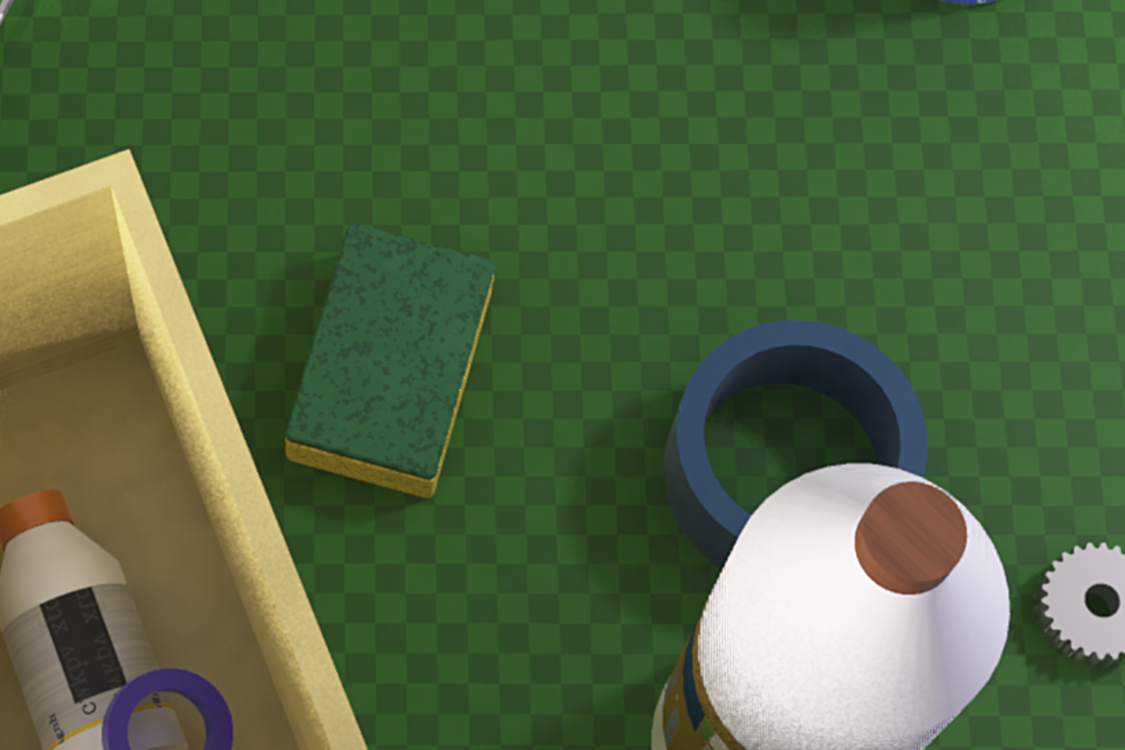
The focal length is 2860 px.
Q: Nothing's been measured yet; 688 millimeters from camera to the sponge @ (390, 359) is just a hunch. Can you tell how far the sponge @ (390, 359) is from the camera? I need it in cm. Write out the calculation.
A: Physical size ~ 6.3 cm
Opposite edges: (314, 338), (466, 381)
Size in the image = sqrt((466 - 314)**2 + (381 - 338)**2) = 158 px
Distance from the camera = focal length * physical size / size in the image = 2860 * 6.3 / 158 = 114.0 cm
